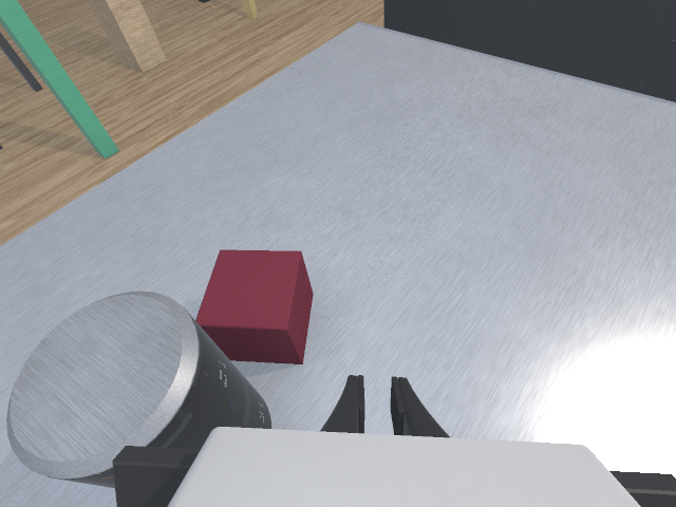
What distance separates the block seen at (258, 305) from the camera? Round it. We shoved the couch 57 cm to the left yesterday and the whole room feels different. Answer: 22 cm
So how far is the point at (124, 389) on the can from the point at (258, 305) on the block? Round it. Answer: 10 cm
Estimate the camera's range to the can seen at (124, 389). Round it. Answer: 12 cm
